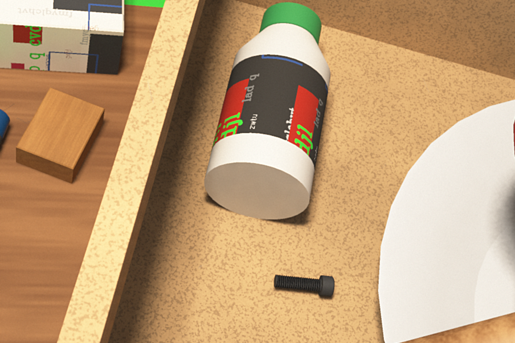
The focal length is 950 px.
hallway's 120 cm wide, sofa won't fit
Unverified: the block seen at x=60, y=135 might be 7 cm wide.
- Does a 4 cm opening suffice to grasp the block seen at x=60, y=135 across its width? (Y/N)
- Y
